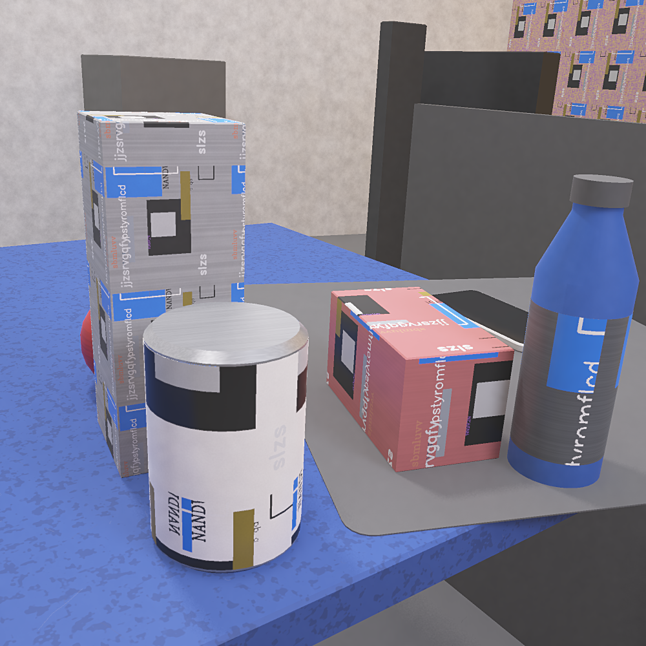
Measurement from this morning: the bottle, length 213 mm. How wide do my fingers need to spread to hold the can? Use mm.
85 mm wide.
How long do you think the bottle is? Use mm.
The answer is 213 mm.
